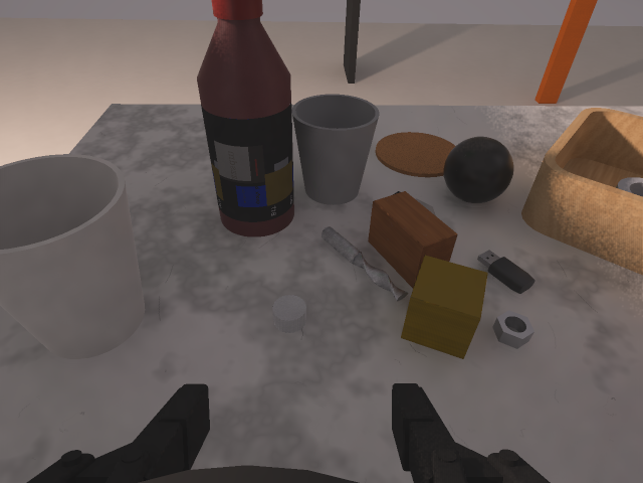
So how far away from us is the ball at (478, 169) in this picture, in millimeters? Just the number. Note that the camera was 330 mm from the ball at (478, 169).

330

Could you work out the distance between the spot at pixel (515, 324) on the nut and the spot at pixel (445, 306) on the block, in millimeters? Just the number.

67

